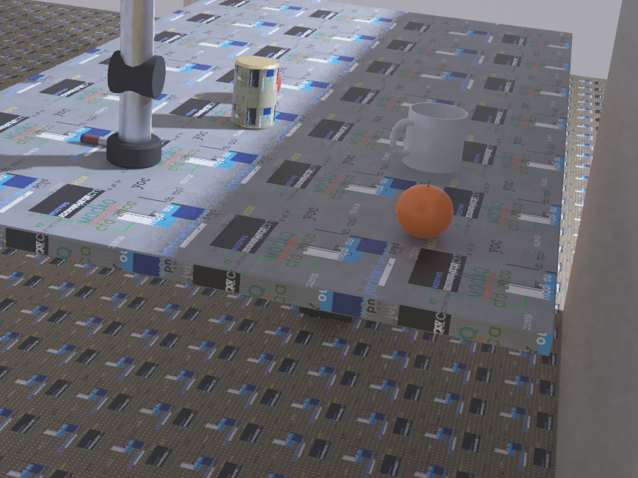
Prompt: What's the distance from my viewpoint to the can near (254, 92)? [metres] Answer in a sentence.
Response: Its depth is about 1.73 m.

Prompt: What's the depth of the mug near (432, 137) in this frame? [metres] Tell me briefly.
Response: Around 1.6 m.

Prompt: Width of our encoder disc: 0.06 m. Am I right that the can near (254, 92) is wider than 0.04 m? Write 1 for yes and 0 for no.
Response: 1

